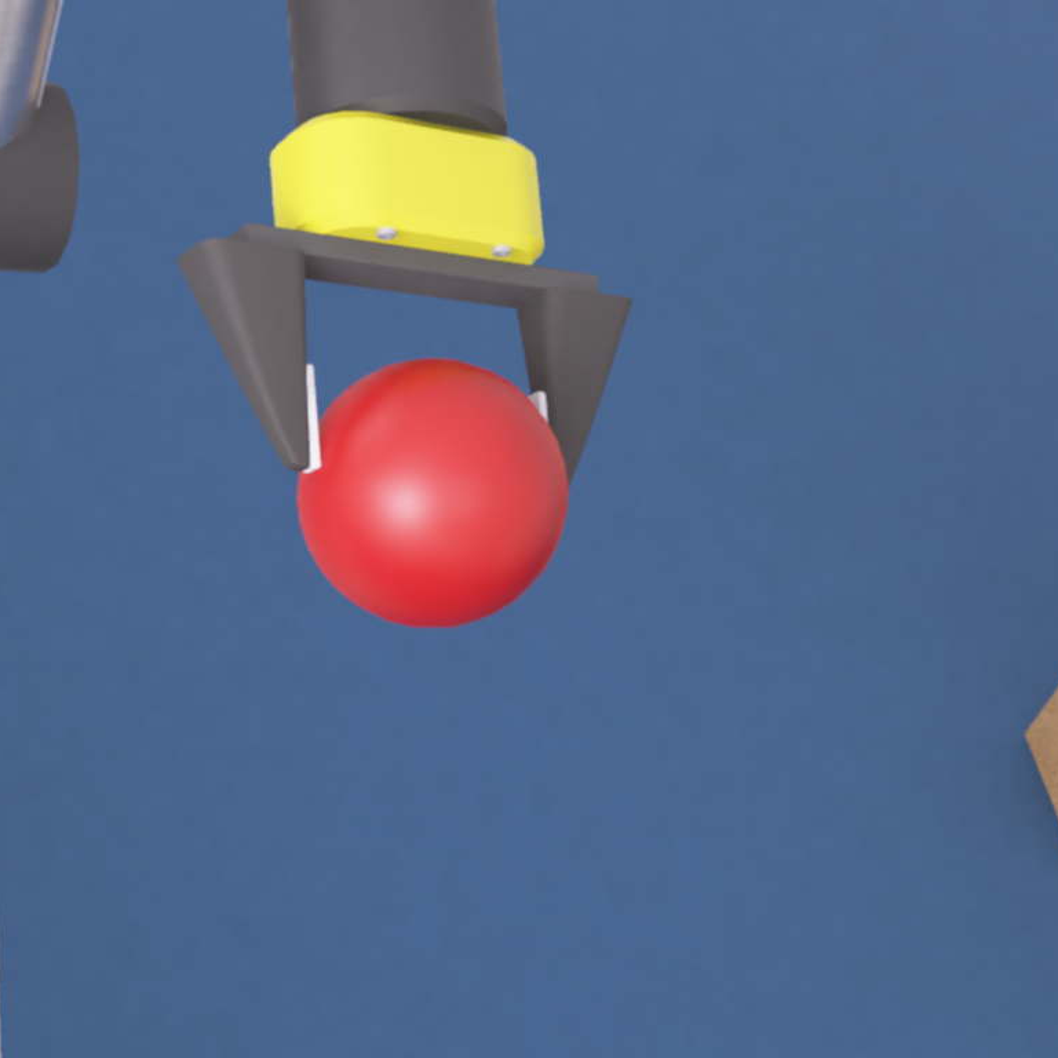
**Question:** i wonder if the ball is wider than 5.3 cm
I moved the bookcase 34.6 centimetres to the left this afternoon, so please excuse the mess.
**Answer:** Yes

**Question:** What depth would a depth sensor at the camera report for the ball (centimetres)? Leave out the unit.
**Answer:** 60.7

